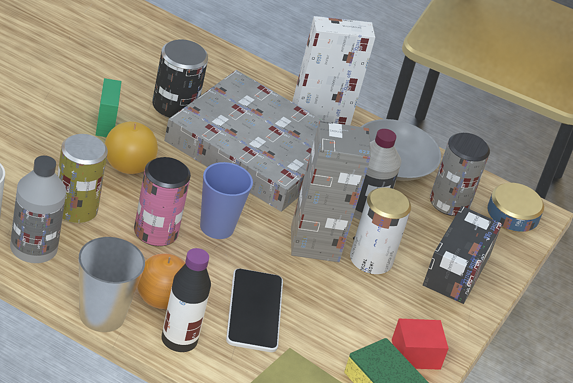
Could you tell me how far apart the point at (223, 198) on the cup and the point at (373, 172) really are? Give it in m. Roughly 0.24 m.
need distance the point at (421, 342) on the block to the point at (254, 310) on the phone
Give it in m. That's roughly 0.24 m.
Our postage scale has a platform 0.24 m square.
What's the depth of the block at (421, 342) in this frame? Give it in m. The depth is 2.34 m.
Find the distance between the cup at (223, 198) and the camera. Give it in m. Somewhere near 2.42 m.
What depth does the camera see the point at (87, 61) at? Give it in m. 2.74 m or so.
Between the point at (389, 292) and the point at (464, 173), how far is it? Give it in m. It's about 0.23 m.
